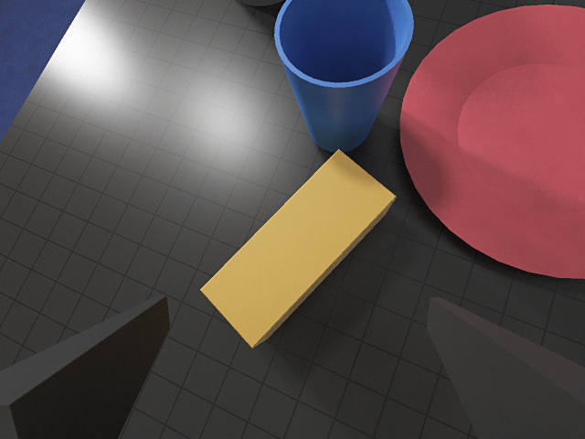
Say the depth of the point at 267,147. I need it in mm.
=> About 306 mm.
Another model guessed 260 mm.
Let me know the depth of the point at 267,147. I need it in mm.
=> About 306 mm.
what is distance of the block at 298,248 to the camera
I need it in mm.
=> About 225 mm.
